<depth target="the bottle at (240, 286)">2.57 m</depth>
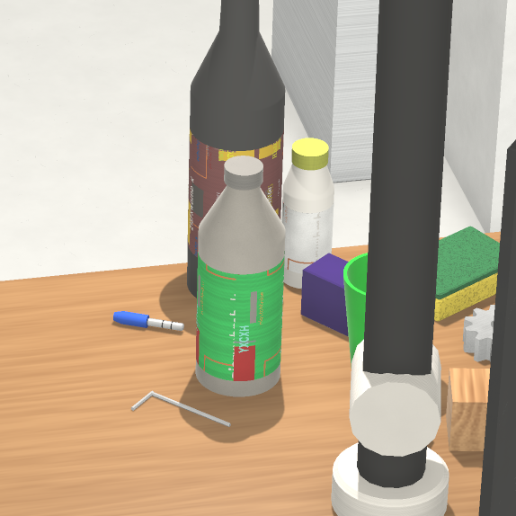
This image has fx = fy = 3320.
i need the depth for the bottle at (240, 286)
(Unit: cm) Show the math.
Depth ≈ 257.0 cm (your figure)
No estimate is needed, so the answer is 257.0 cm.
